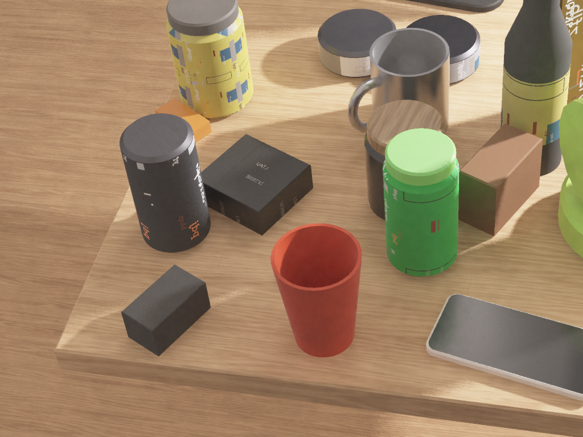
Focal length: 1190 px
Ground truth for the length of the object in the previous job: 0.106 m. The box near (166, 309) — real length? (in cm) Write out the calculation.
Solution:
Distance from the camera ≈ 104.3 cm
Opposite edges: (133, 340), (199, 278)
Size in the image = sqrt((199 - 133)^2 + (340 - 278)^2) = 91 px
Real size = distance from the camera * size in the image / focal length = 104.3 * 91 / 1190 = 8.0 cm
